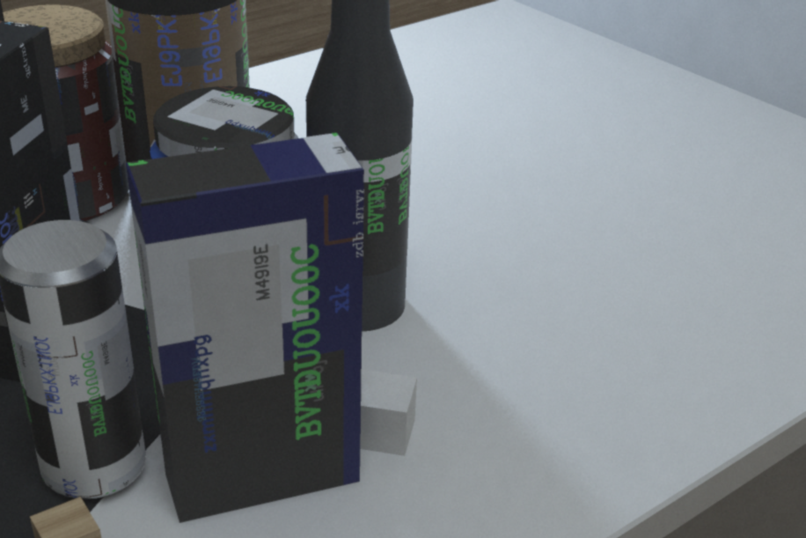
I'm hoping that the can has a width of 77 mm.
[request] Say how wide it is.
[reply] The can: about 52 mm.
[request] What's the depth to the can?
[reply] About 495 mm from the camera.
